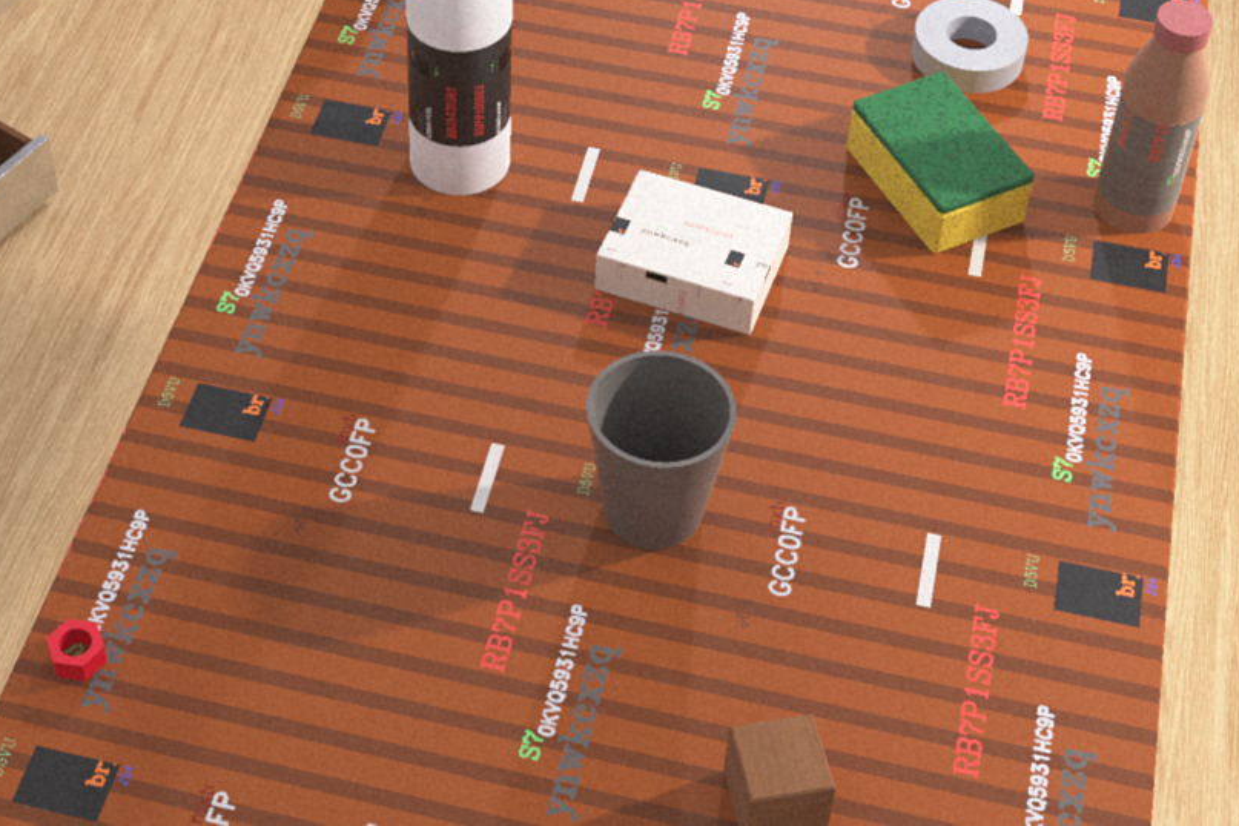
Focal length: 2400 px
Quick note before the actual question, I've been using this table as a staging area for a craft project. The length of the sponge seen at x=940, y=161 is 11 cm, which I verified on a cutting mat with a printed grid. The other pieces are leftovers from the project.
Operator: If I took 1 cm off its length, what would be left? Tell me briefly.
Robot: It works out to 10 cm.
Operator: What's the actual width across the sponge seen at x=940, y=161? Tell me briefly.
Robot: The width across the sponge seen at x=940, y=161 works out to 8 cm.
